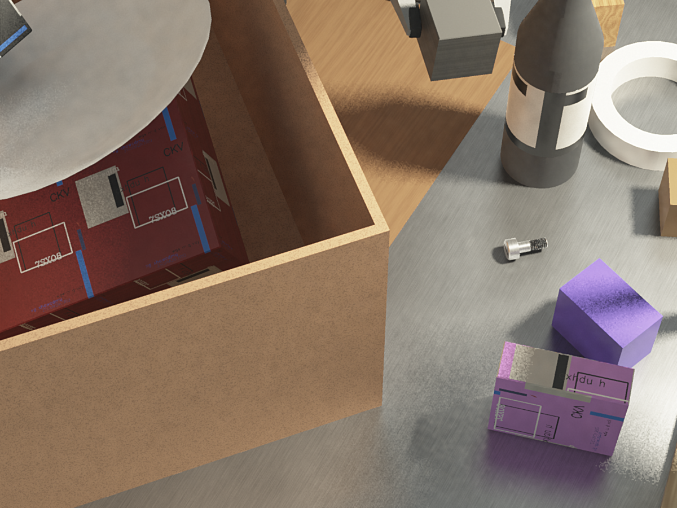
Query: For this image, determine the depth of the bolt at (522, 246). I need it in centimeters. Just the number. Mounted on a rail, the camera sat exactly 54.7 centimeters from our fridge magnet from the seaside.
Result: 115.6
